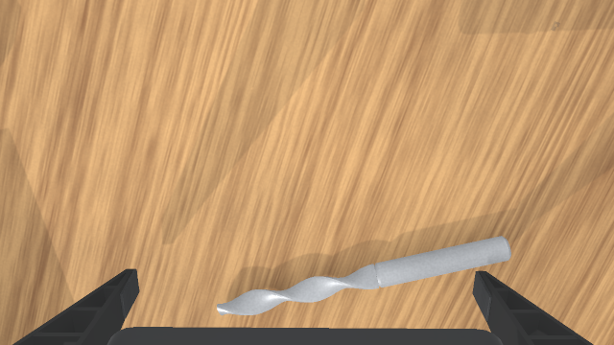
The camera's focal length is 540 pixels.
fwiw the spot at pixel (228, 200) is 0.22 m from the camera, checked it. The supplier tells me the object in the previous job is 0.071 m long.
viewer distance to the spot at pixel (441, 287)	0.235 m.
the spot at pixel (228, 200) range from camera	0.22 m.
